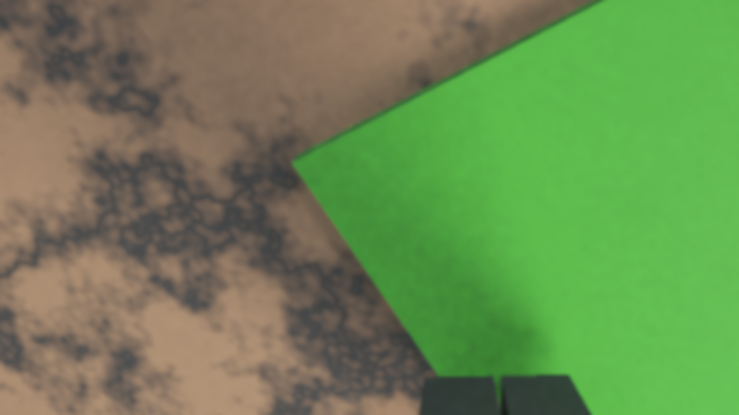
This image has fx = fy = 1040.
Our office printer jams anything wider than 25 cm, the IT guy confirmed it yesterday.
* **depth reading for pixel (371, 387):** 15.8 cm.
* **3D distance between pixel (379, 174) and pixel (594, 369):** 4.1 cm.
